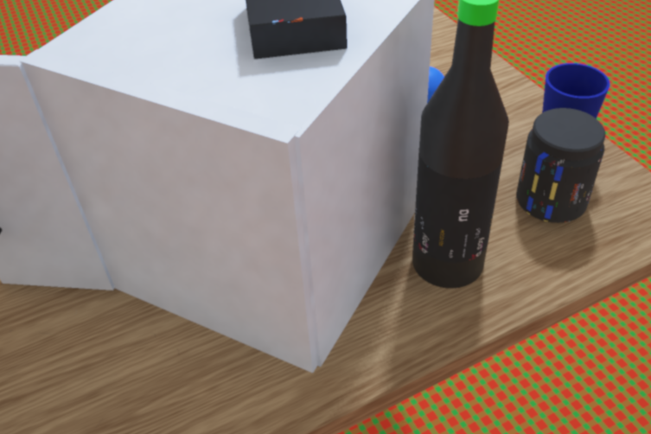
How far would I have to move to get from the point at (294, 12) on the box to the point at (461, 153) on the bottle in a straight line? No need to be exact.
About 18 cm.
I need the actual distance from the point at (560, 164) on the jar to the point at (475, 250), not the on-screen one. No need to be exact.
About 13 cm.
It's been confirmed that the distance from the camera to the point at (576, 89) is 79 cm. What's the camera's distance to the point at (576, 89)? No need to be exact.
79 cm.
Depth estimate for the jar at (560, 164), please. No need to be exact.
About 69 cm.
